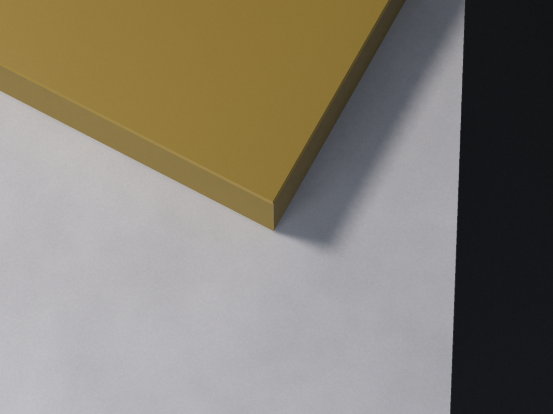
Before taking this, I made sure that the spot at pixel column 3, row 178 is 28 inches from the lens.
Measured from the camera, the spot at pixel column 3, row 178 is 28 inches away.
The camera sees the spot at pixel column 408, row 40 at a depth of 28.6 inches.
